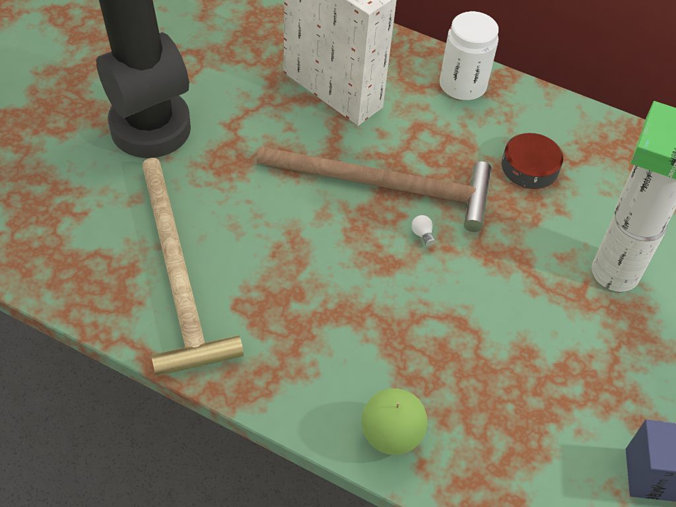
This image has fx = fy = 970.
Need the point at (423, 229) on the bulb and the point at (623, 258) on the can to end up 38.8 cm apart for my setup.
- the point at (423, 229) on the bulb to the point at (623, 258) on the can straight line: 26.4 cm
